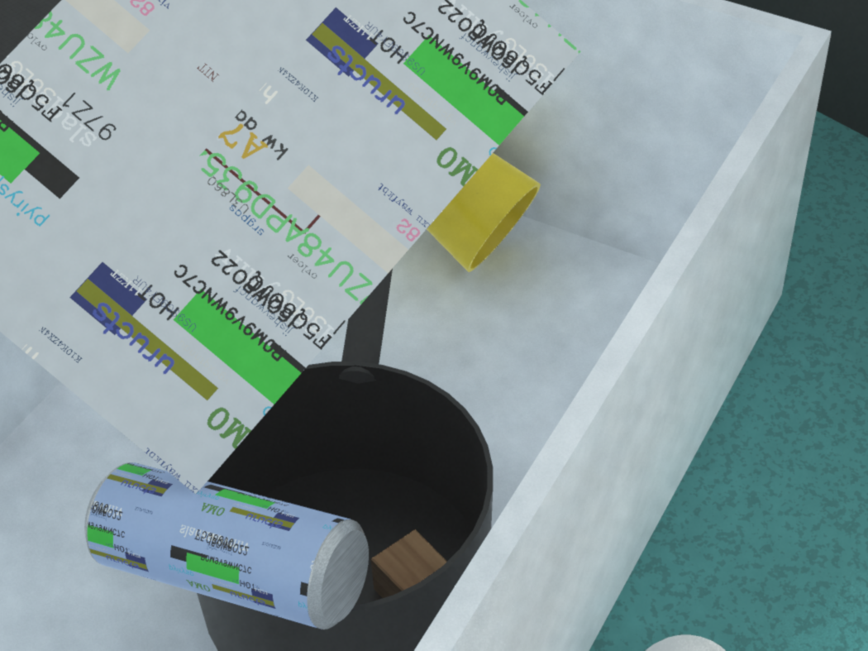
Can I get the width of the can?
52 mm.

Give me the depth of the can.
726 mm.

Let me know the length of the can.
140 mm.

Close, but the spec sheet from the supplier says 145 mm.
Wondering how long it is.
145 mm.

